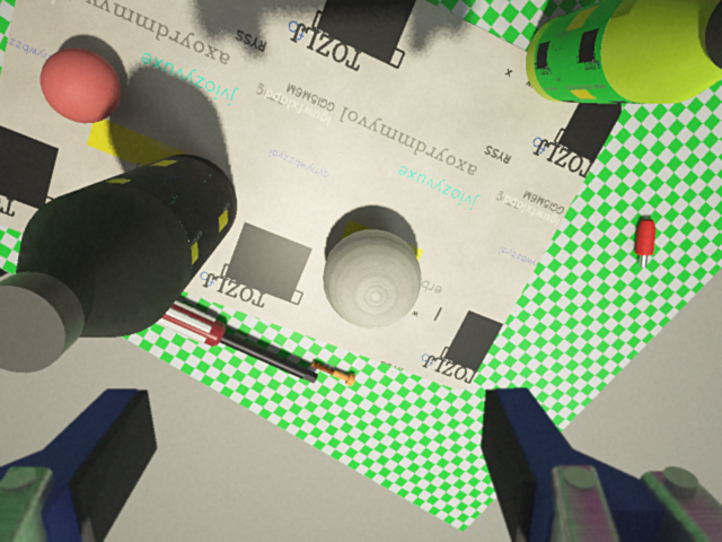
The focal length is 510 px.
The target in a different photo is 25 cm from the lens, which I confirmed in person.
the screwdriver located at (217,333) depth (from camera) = 36.9 cm
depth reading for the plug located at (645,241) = 37.1 cm
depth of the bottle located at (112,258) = 19 cm
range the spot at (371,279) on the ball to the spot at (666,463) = 133.8 cm
